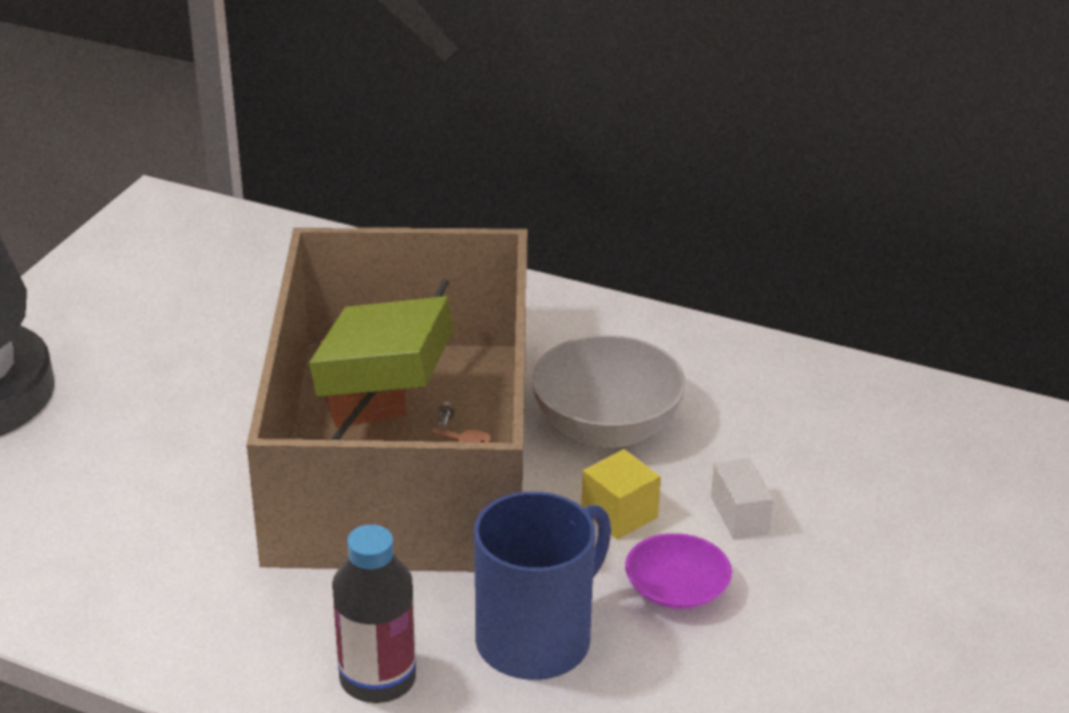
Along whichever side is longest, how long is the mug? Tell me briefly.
close to 0.13 m
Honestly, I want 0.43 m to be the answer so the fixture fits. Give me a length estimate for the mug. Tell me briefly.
It comes to about 0.13 m.
